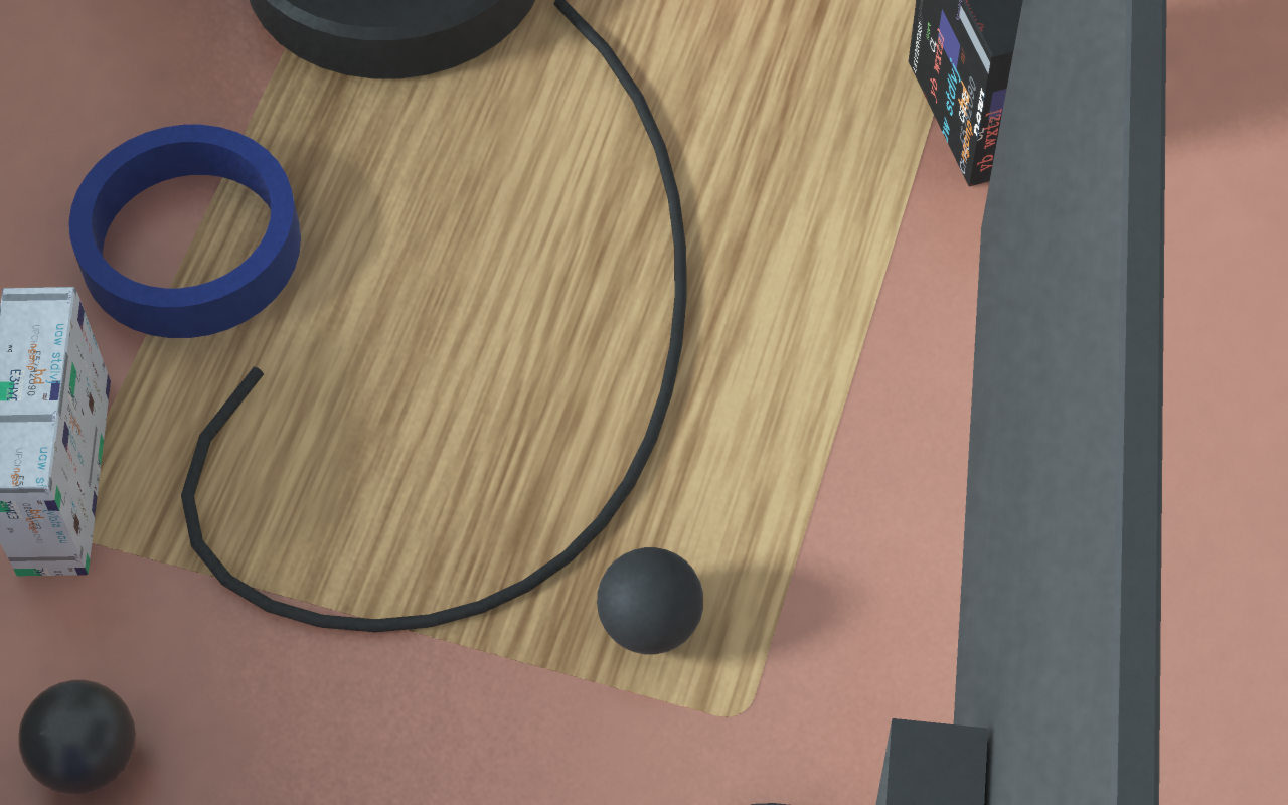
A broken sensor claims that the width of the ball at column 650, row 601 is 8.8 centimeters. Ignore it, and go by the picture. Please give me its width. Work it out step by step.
Distance ≈ 93.7 cm
Edges: (597, 600), (702, 600)
Size in the image = 702 − 597 = 105 px
Focal length ≈ 2460 px
Real size = distance × size in the image / focal length = 93.7 × 105 / 2460 = 4.0 cm
